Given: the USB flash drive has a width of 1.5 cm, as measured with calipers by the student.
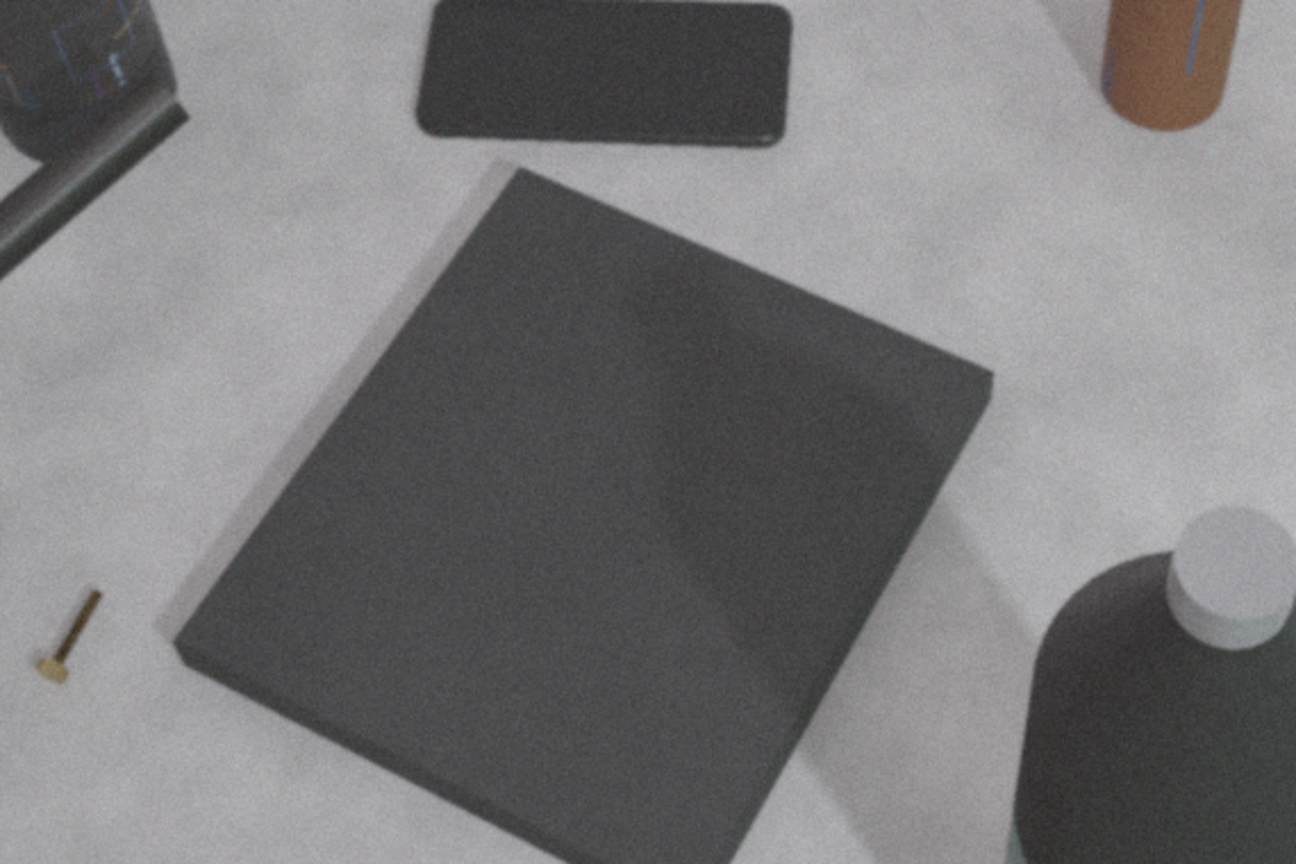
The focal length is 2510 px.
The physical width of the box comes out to 21.6 cm.
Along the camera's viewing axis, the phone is 106.6 cm out.
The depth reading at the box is 92.3 cm.
